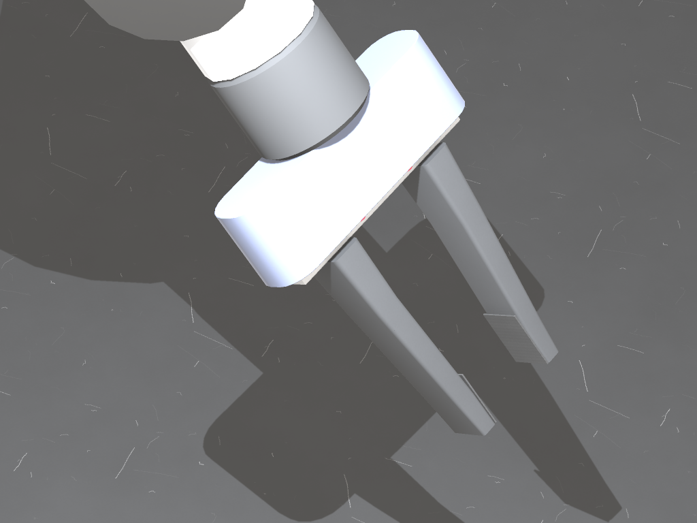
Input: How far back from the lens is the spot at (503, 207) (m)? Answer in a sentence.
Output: The camera is 1.86 meters from the spot at (503, 207).
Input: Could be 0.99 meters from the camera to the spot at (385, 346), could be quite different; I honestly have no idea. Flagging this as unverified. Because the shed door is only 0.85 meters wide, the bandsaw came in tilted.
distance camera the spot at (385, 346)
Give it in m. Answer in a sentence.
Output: The camera is 1.49 meters from the spot at (385, 346).
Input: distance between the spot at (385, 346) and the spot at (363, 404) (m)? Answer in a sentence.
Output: They're about 0.27 meters apart.
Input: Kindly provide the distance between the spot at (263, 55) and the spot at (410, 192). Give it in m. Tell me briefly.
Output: About 0.12 meters.
